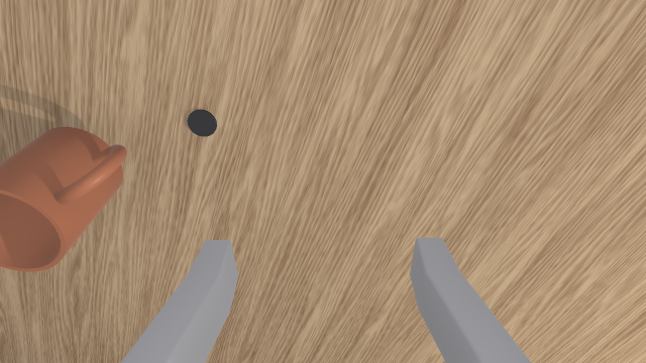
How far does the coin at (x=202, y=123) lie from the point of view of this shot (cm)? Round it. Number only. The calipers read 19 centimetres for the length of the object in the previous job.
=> 30
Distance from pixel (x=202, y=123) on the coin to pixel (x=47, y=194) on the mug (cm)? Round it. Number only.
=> 11
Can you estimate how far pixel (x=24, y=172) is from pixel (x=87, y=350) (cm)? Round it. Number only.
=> 30
